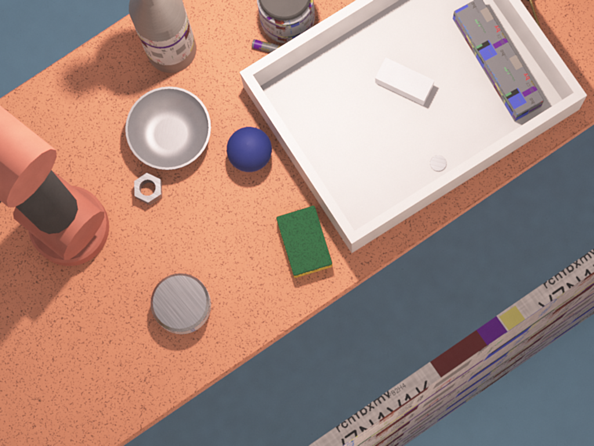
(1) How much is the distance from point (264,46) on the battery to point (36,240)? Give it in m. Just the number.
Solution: 0.44
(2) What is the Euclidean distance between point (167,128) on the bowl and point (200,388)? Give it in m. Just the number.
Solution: 0.39
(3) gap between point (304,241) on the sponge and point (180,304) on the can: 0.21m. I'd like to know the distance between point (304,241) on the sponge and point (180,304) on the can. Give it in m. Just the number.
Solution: 0.21
